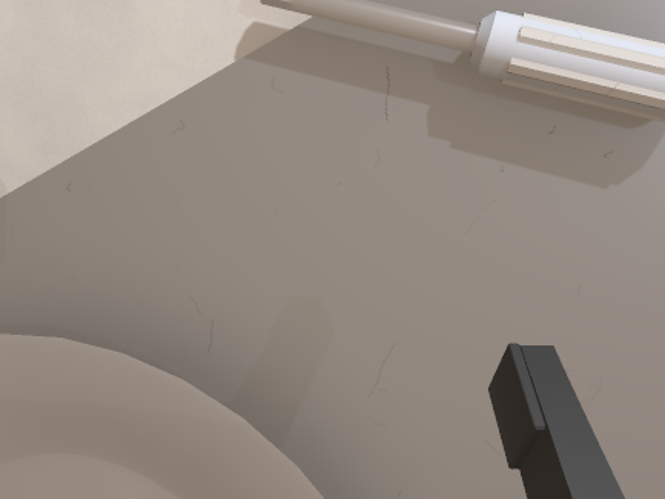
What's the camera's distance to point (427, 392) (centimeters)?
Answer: 20.5
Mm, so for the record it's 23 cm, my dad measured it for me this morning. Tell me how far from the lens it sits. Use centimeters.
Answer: 23
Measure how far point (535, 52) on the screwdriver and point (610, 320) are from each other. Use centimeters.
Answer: 9.3
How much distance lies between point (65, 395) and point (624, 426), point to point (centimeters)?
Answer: 20.2
